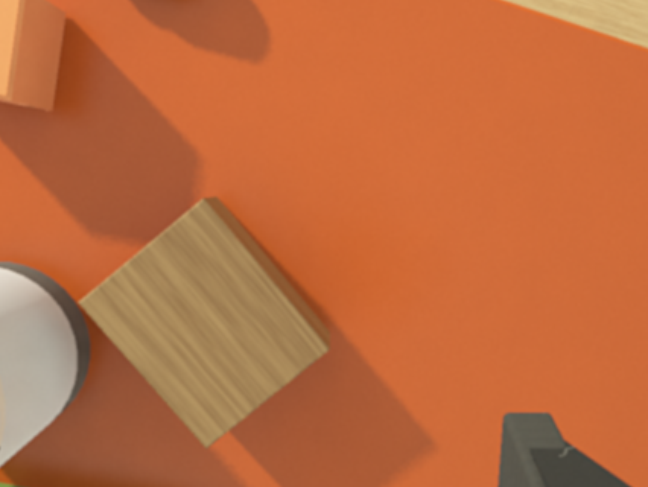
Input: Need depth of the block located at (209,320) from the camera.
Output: 248 millimeters
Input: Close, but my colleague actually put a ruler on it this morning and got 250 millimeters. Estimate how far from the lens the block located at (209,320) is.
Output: 250 millimeters
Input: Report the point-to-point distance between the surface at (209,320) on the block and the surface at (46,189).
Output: 87 millimeters
